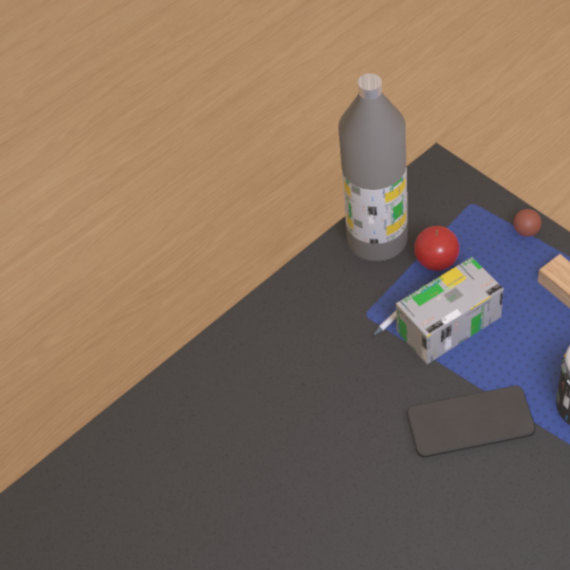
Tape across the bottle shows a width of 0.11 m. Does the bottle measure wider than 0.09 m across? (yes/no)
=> Yes.
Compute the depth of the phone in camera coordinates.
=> 2.08 m.
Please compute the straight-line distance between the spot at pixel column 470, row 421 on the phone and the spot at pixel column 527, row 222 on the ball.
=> 0.41 m.
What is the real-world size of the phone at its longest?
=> 0.2 m.
